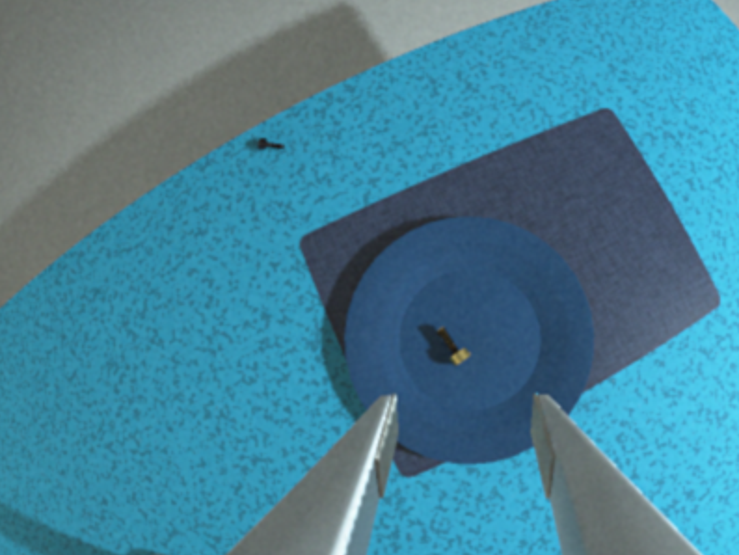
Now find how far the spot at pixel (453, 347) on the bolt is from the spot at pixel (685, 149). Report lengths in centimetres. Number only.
36.8
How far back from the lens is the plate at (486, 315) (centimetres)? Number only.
42
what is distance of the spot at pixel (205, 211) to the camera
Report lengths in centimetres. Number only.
50.1
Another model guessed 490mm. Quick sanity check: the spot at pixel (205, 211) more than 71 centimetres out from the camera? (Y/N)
N
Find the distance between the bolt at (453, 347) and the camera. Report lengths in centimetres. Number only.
40.7
